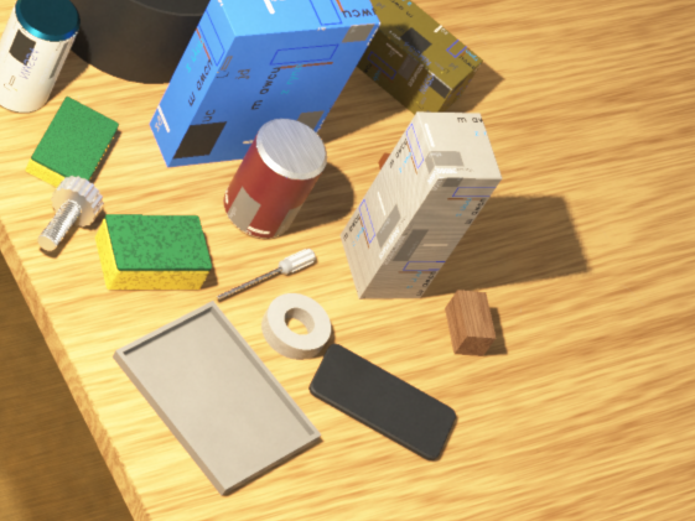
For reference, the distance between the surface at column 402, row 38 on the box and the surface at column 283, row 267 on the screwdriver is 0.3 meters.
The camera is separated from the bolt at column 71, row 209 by 2.4 meters.
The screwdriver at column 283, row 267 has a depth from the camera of 2.5 meters.
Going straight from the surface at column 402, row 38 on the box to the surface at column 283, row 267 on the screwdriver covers 0.3 meters.
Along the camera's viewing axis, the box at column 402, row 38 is 2.7 meters out.
